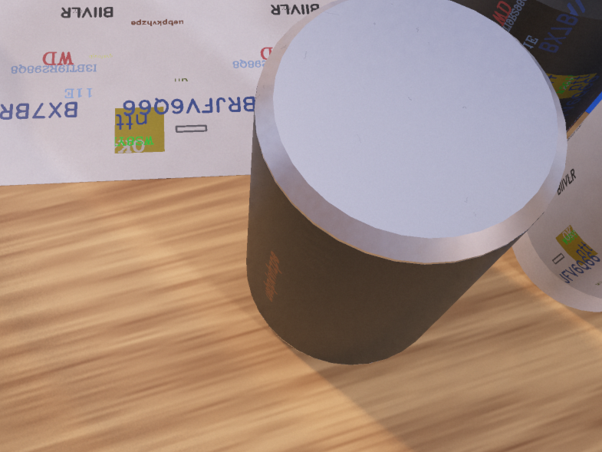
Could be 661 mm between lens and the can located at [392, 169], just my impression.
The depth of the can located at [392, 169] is 148 mm.
